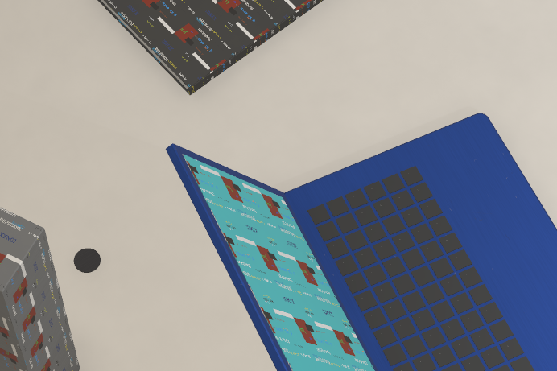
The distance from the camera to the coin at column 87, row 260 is 1.5 metres.
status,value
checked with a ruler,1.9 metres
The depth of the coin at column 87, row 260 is 1.9 metres.
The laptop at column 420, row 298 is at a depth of 1.9 metres.
